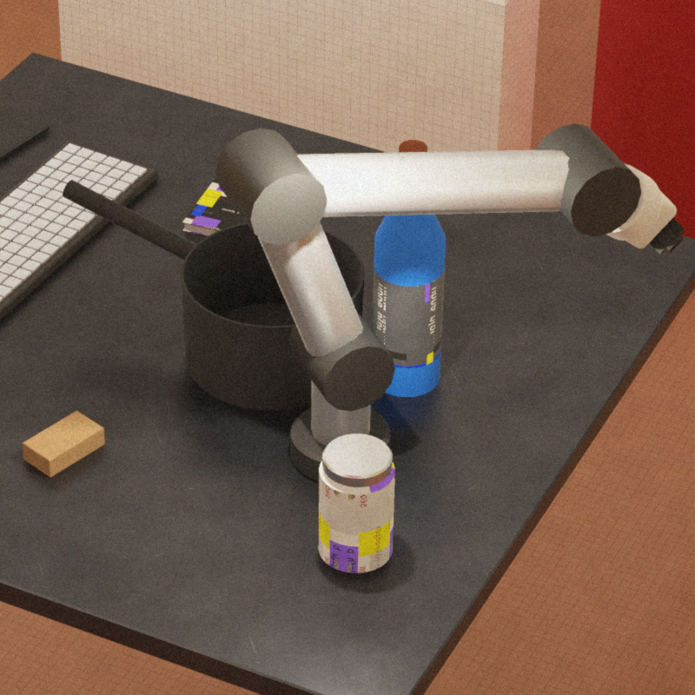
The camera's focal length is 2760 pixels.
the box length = 0.08 metres.
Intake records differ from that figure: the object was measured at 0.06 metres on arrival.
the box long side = 0.06 metres.
